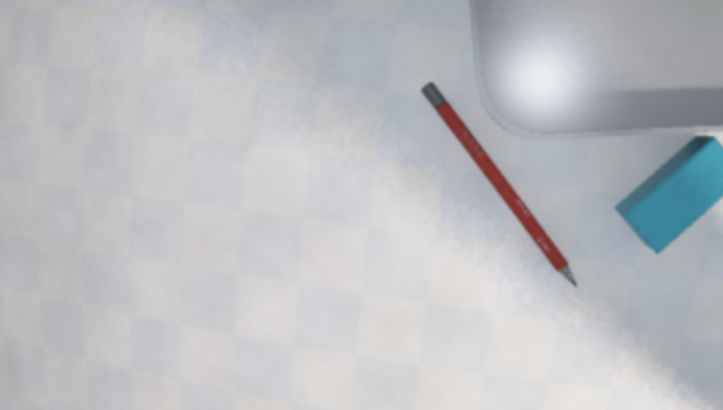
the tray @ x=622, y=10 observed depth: 13.2 inches
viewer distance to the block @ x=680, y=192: 12.3 inches
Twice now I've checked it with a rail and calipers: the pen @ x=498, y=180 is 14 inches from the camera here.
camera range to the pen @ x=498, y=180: 14 inches
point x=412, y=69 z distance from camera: 14.4 inches
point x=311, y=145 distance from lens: 15.1 inches
